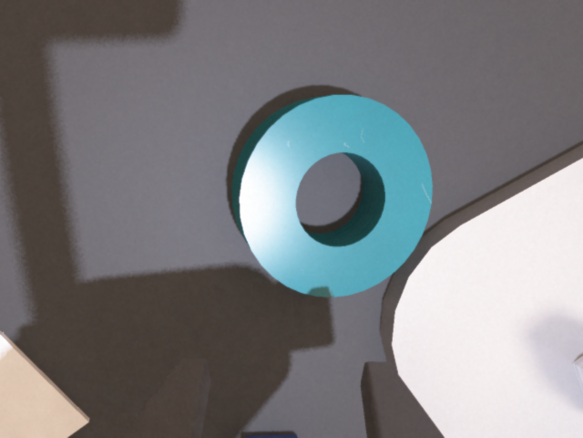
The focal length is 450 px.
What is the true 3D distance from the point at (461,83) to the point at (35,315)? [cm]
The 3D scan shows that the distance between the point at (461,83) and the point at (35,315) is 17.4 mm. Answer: It looks closer to 17.4 cm, so I'd double-check that 17.4 mm.
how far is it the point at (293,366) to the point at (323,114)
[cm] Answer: 10 cm
